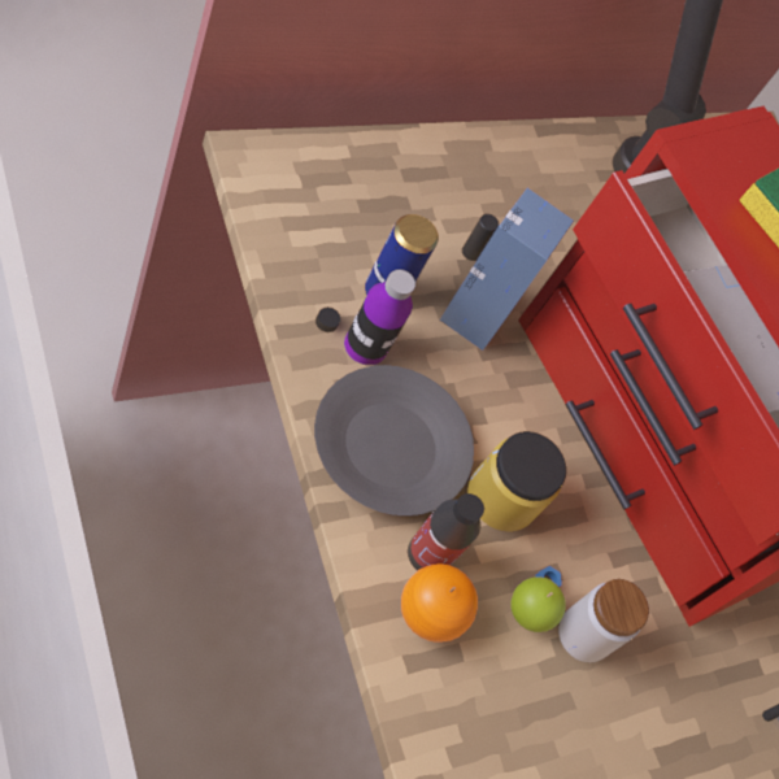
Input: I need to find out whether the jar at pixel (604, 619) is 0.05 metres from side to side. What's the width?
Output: 0.06 metres
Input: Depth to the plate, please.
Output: 1.47 metres
